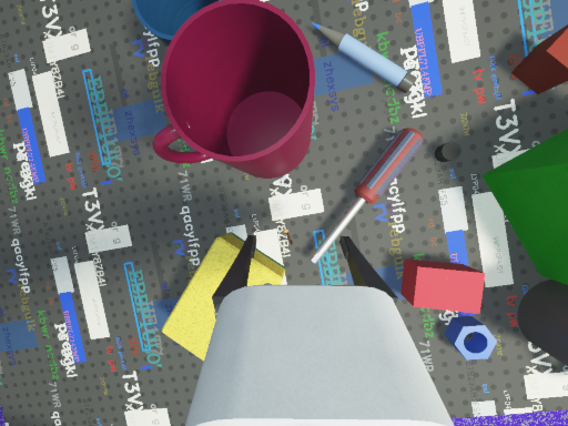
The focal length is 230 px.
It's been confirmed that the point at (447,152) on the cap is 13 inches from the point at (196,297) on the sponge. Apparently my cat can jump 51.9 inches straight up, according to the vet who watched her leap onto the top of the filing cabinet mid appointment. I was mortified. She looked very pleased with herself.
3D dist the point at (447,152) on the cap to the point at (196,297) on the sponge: 13 inches
